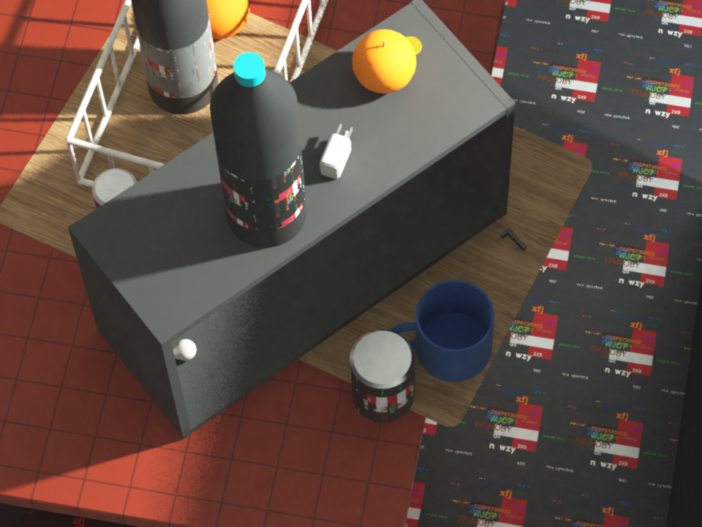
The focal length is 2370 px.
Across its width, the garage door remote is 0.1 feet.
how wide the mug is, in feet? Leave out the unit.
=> 0.4
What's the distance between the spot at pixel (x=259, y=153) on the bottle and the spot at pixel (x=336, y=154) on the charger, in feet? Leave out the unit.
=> 0.7
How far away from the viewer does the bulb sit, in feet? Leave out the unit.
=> 9.1
